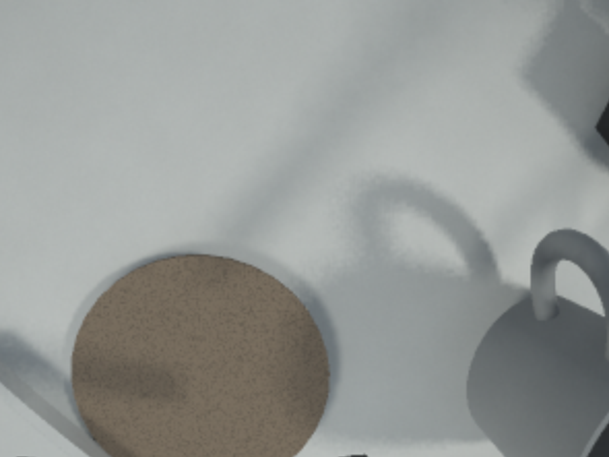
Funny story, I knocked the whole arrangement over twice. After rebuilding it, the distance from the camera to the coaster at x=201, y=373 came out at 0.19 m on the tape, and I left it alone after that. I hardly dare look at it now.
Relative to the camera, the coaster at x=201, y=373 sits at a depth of 0.19 m.
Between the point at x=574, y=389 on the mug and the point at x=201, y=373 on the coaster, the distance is 0.147 m.
